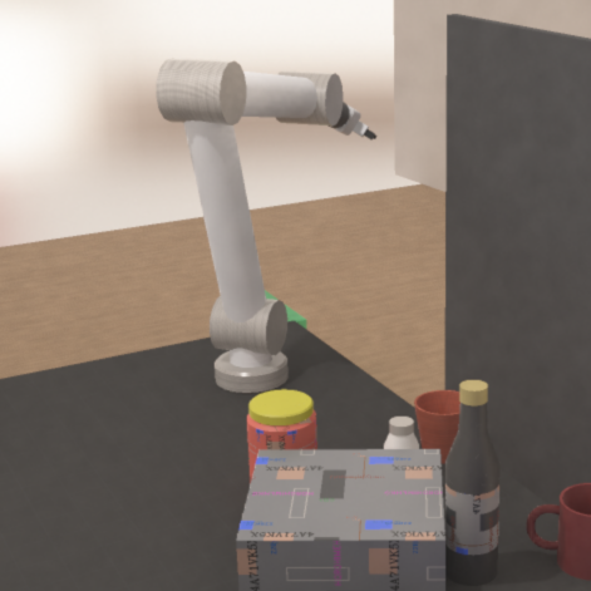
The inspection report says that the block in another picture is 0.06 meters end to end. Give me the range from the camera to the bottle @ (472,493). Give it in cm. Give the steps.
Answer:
Actual size ~ 23.6 cm
Endpoints: (472, 380), (472, 585)
Size in the image = 585 - 380 = 205 px
Focal length ~ 1210 px
Distance from the camera = focal length * actual size / size in the image = 1210 * 23.6 / 205 = 139.3 cm
